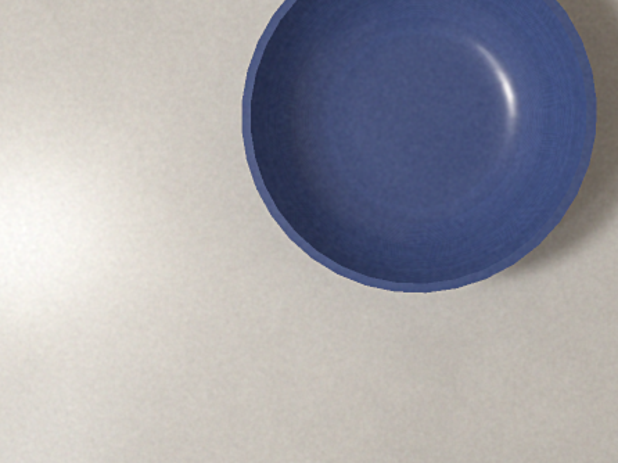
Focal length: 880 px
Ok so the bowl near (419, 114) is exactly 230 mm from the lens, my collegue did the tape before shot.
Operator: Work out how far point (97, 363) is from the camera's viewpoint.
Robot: 253 mm.
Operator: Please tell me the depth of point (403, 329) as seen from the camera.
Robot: It's 237 mm away.
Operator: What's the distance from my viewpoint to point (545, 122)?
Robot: 218 mm.
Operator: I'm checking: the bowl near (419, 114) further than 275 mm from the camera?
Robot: nope
